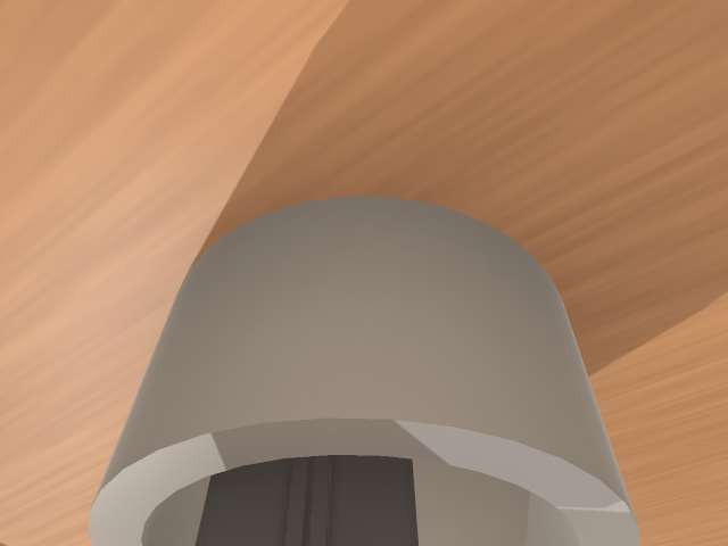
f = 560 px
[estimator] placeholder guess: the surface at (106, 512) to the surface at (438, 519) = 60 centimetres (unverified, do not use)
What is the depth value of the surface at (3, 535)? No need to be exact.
Roughly 21 centimetres

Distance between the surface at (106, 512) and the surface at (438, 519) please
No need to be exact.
Roughly 8 centimetres

